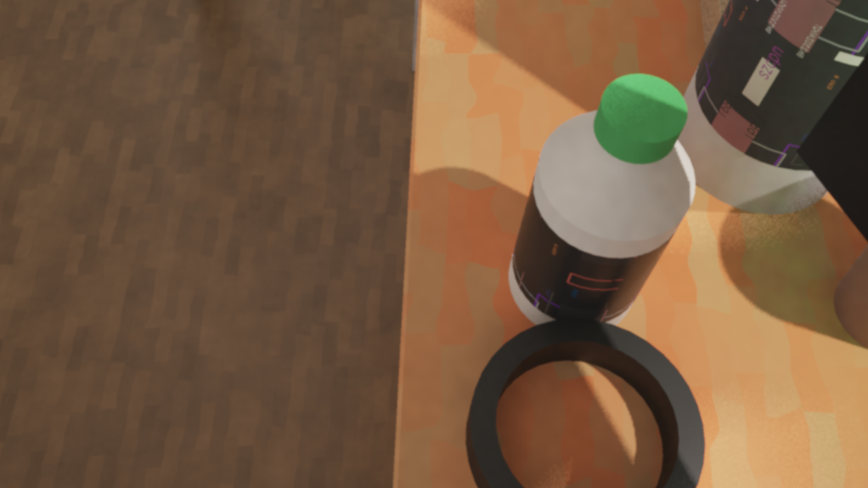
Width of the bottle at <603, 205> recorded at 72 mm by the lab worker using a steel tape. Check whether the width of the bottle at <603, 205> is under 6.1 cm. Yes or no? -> no
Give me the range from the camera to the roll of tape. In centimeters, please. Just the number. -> 48.1
